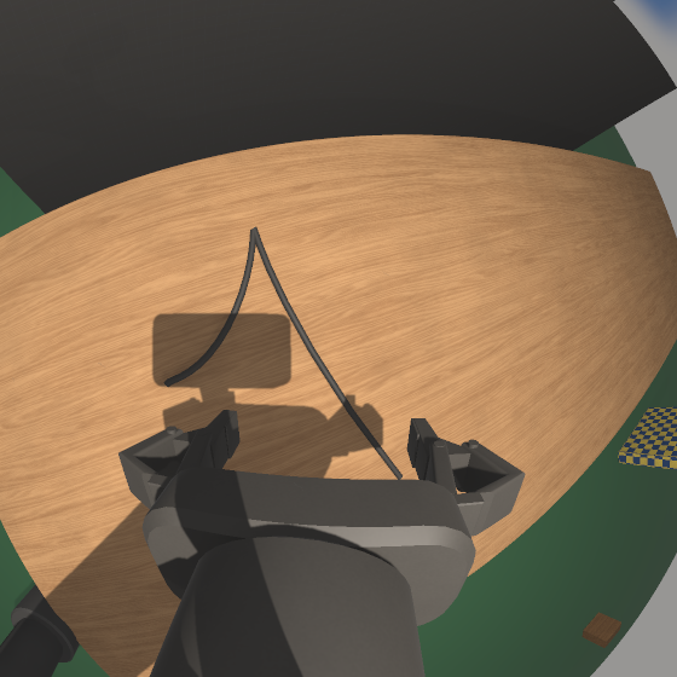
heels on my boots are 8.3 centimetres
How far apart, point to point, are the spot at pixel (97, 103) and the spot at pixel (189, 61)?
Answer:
16.4 centimetres
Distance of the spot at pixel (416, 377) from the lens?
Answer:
34 centimetres
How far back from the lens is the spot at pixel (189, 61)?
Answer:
34.8 centimetres
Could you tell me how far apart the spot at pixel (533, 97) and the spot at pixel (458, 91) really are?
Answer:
29.8 centimetres
